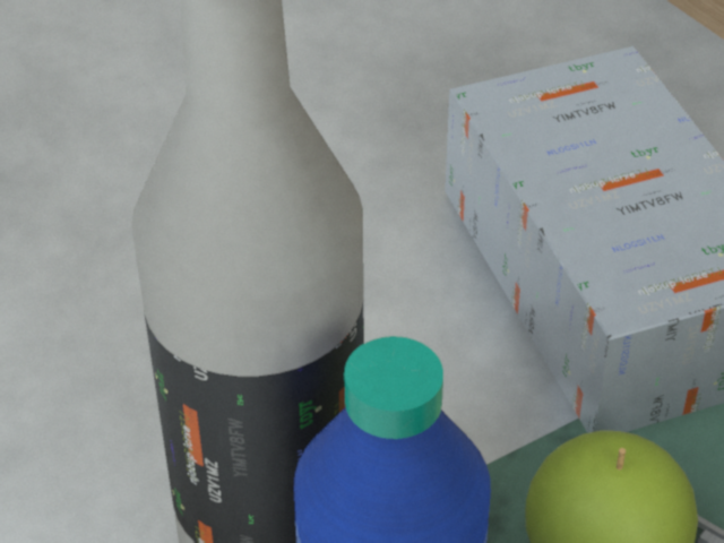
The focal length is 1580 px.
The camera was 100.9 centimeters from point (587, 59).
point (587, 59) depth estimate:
100.9 centimeters.
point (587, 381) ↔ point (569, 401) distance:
3.9 centimeters.
